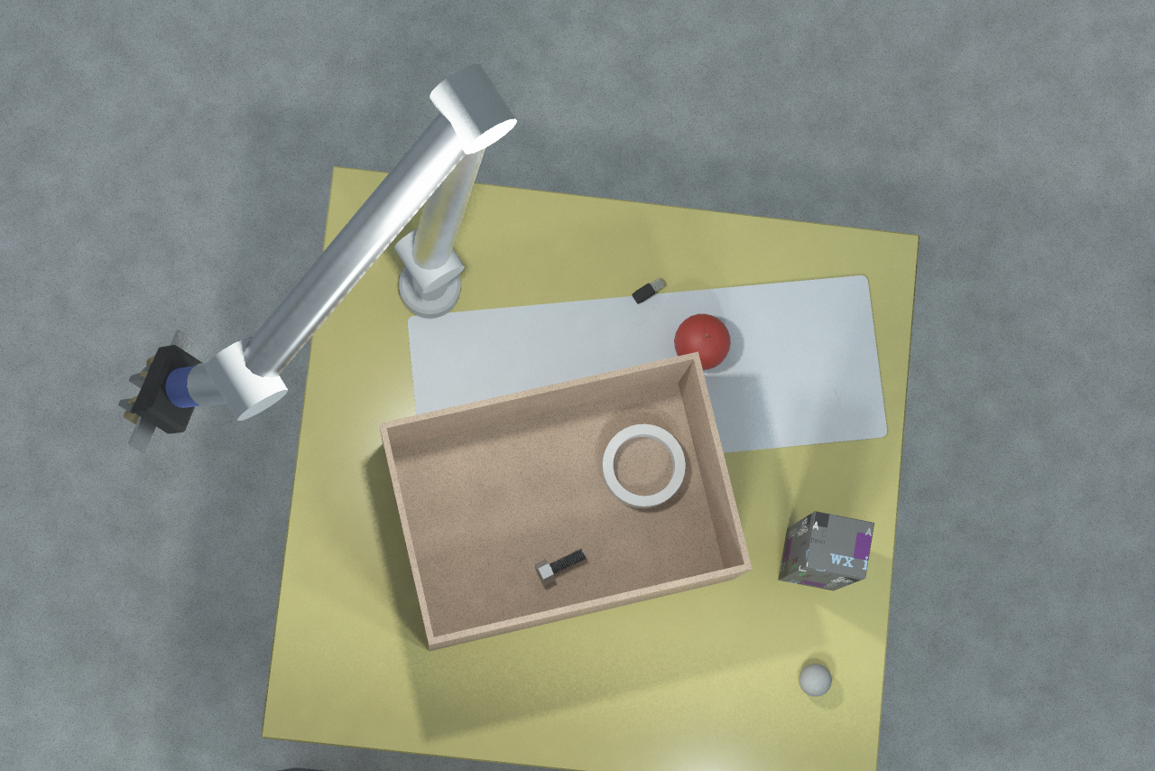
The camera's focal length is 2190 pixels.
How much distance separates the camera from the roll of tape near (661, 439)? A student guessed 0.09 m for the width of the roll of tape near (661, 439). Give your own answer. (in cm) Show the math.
Actual size ~ 10.2 cm
Edge pixels: (613, 495), (672, 437)
Size in the image = sqrt((672 - 613)**2 + (495 - 437)**2) = 83 px
Depth = focal length * actual size / size in the image = 2190 * 10.2 / 83 = 269.1 cm
